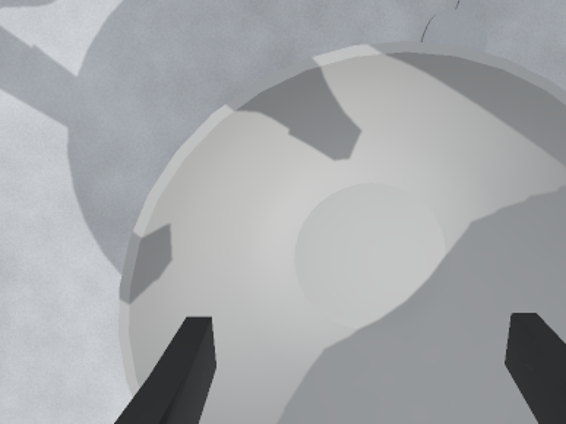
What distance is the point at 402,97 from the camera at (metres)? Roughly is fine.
approx. 0.14 m
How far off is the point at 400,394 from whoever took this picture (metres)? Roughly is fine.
approx. 0.19 m
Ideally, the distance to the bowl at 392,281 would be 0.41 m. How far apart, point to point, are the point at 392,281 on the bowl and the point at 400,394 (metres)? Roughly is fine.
approx. 0.05 m
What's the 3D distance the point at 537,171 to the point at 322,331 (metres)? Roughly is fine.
approx. 0.11 m
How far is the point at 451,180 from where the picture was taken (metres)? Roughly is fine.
approx. 0.17 m
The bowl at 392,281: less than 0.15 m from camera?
no
